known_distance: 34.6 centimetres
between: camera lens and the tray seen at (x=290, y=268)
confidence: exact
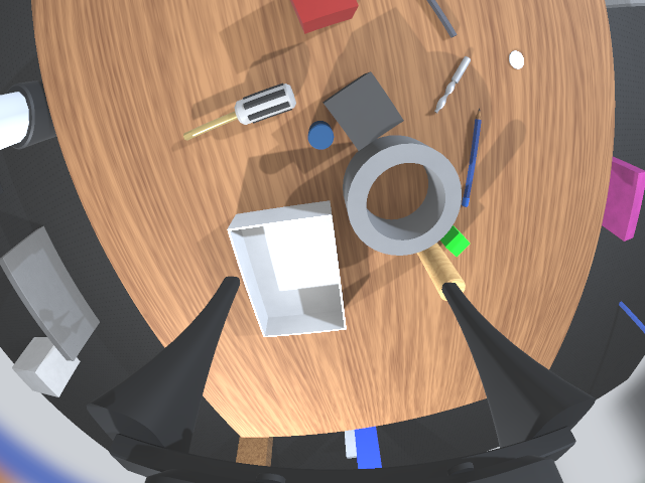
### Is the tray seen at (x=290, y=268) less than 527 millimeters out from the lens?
Yes

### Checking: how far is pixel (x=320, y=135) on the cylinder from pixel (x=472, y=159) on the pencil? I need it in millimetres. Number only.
165

